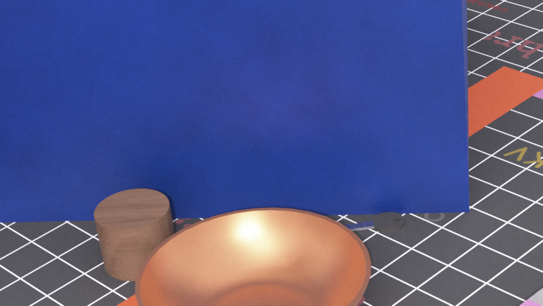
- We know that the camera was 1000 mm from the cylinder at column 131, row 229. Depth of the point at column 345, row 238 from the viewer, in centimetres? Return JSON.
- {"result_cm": 97.4}
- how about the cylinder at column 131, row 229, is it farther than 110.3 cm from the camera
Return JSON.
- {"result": false}
